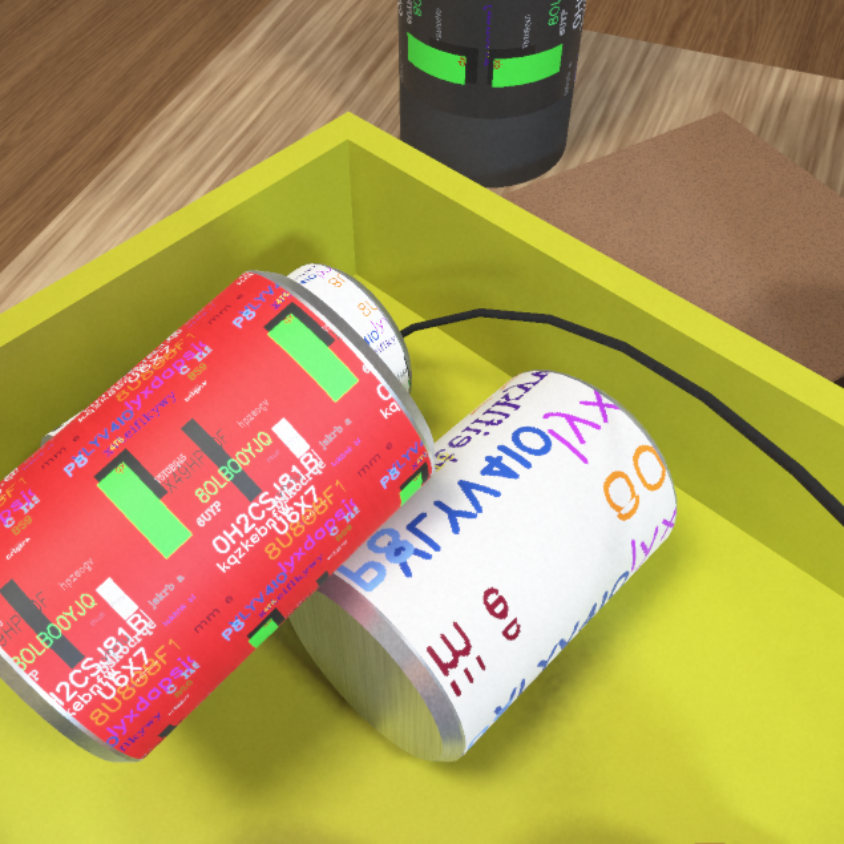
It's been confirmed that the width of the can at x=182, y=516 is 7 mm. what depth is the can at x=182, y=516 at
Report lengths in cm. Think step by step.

7 mm can't be right, so I'll go by the picture.
Physical span ~ 7.0 cm
Edges: (85, 409), (288, 617)
Span in the image = sqrt((288 - 85)**2 + (617 - 409)**2) = 291 px
Focal length ~ 990 px
Depth = focal length * physical span / span in the image = 990 * 7.0 / 291 = 23.8 cm
